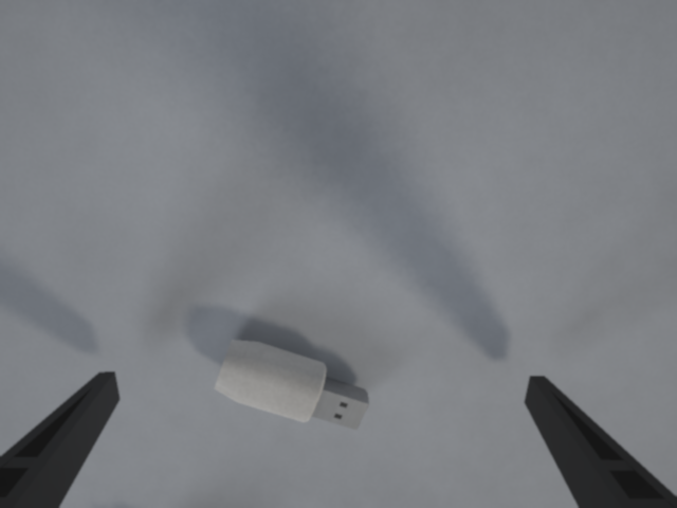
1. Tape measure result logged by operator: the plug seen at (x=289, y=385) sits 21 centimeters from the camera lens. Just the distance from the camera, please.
21 centimeters
